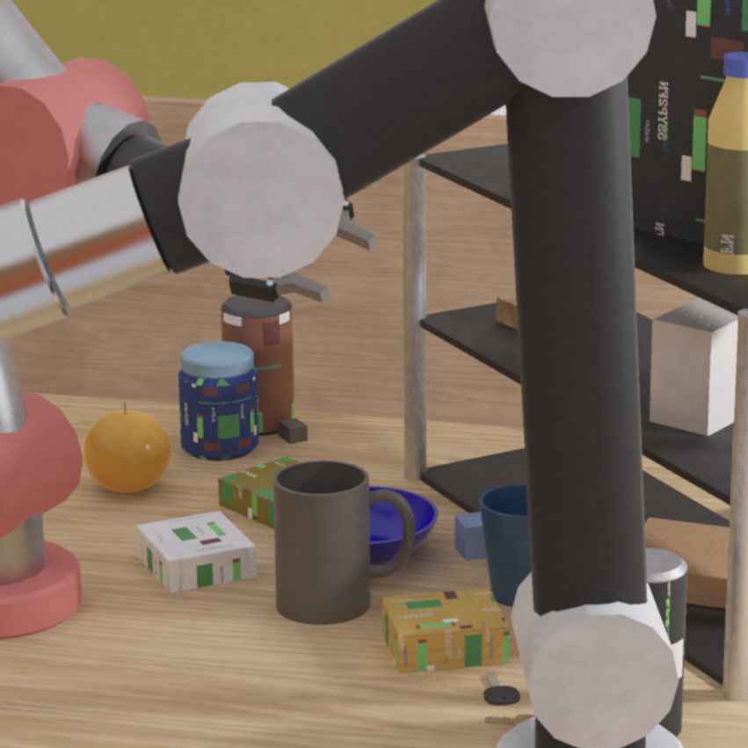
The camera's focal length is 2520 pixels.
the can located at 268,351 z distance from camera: 7.6 ft
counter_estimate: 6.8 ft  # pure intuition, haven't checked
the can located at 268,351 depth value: 7.6 ft
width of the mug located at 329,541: 0.4 ft
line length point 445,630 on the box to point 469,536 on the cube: 0.7 ft
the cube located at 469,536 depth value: 6.8 ft
